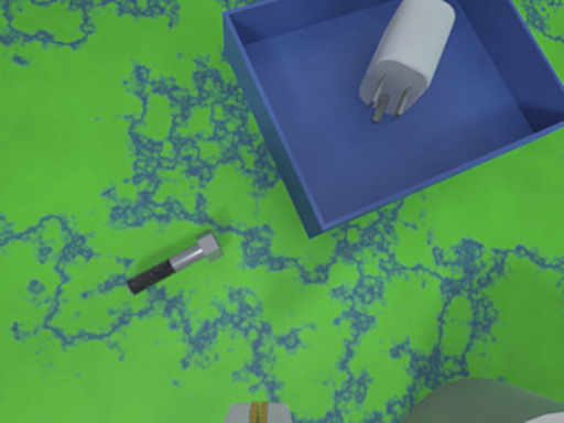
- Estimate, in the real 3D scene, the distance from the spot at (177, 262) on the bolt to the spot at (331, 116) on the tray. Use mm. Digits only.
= 106
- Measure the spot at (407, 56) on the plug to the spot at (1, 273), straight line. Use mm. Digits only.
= 198
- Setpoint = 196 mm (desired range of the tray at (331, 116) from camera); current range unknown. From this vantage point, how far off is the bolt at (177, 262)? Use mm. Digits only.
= 152
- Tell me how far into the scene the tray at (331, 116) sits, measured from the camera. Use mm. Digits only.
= 184
